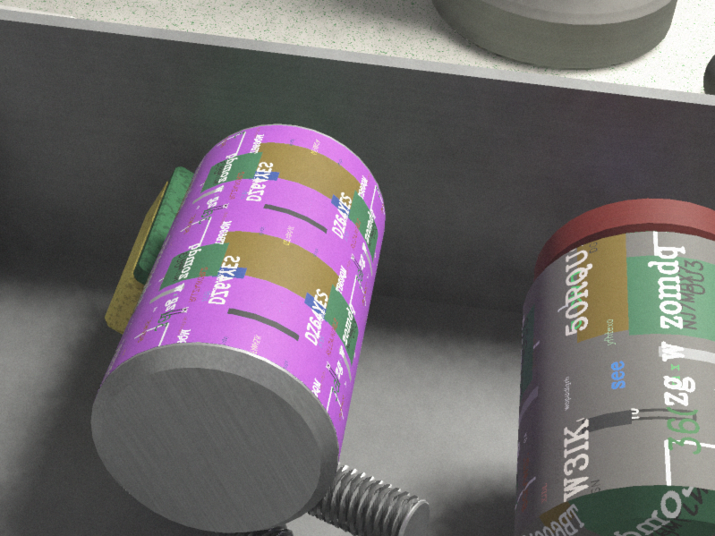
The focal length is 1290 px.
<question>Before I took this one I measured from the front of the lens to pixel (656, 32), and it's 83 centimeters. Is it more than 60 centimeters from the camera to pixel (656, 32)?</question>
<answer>yes</answer>
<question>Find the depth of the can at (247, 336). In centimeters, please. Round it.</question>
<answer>38 centimeters</answer>
